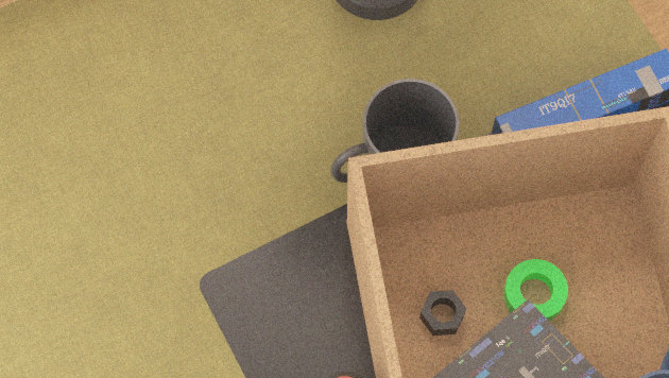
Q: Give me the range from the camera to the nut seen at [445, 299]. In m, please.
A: 1.51
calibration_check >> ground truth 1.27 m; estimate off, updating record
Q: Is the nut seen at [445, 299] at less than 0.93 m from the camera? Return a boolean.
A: false
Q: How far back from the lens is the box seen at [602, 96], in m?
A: 1.32
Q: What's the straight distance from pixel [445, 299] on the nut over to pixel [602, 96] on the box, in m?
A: 0.22
